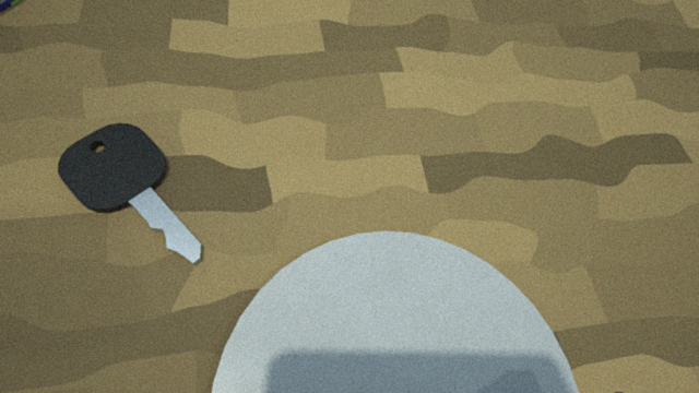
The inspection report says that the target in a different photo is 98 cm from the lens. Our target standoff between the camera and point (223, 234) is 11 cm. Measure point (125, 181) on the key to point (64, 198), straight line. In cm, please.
1.7 centimeters

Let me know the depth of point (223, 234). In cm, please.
12.5 centimeters

